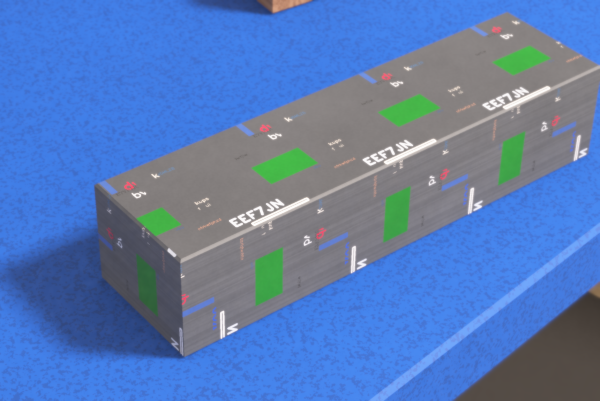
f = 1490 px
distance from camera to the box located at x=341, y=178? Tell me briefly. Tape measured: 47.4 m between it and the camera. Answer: 47.4 m can't be right. It looks like about 47.4 cm.
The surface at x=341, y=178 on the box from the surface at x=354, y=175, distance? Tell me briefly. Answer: Approximately 0.5 cm.
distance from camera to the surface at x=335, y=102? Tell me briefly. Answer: Approximately 50.8 cm.
